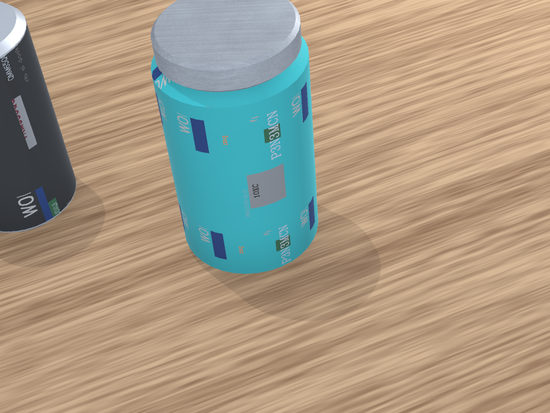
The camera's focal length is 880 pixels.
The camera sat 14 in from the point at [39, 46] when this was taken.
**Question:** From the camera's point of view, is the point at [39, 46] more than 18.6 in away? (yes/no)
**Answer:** No

